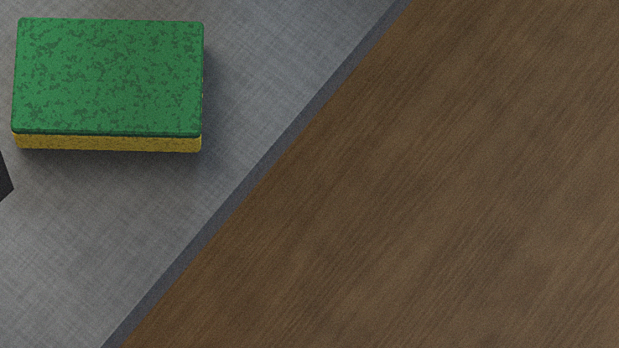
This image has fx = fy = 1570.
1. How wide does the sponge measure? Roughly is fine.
6 cm
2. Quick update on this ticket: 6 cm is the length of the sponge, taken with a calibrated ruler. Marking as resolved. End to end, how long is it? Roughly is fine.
6 cm
